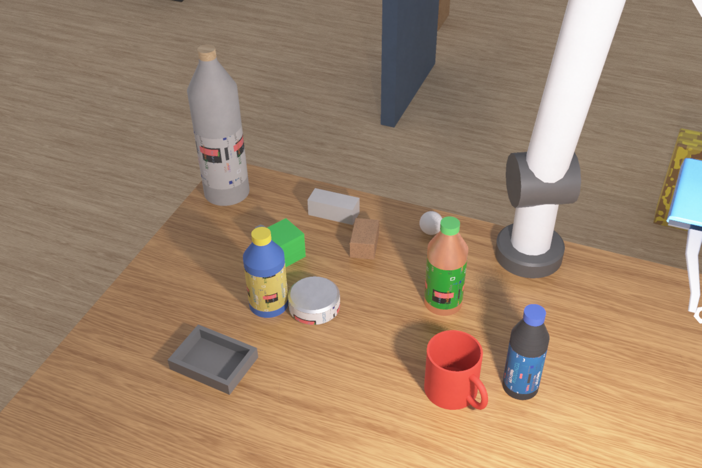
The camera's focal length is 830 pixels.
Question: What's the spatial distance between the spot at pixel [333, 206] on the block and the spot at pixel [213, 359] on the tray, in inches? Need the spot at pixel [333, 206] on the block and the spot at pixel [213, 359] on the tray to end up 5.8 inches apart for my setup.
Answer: 15 inches

